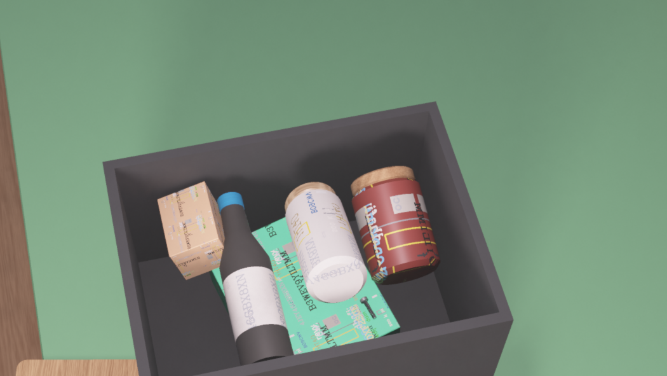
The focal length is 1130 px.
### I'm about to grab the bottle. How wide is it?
0.06 m

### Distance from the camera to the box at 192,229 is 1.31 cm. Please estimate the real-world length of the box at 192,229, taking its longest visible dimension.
0.1 m

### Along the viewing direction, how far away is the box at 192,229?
That 1.31 cm doesn't fit this picture. I'd estimate 1.31 m.

